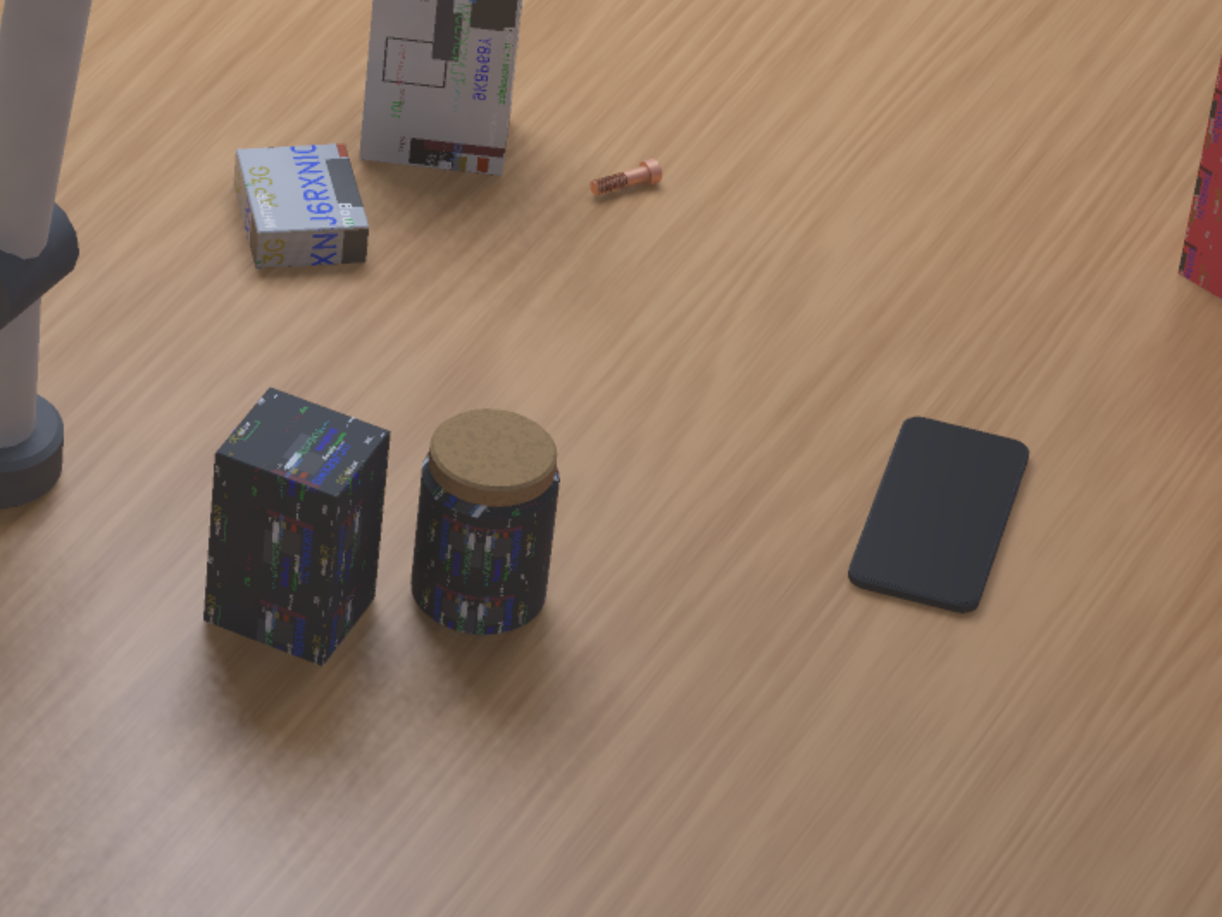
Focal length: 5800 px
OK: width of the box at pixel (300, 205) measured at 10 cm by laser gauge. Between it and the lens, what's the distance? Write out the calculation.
Actual size: about 10.0 cm, as given
Opposite edges: (239, 209), (360, 202)
Apparent size = sqrt((360 - 239)^2 + (209 - 202)^2) = 121 px
Depth = focal length * actual size / apparent size = 5800 * 10.0 / 121 = 479.3 cm
